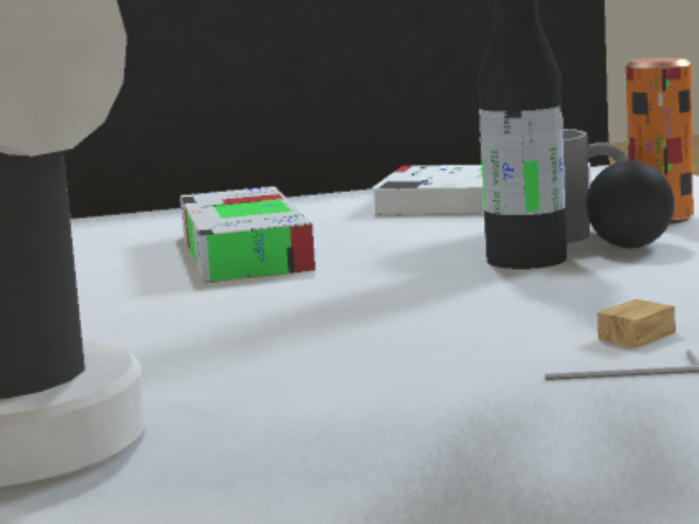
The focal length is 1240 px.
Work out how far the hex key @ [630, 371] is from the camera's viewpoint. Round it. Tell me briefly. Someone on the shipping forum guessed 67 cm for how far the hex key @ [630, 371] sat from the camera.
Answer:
It's roughly 65 cm from the lens.
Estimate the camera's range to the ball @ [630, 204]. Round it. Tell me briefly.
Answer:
Close to 91 cm.
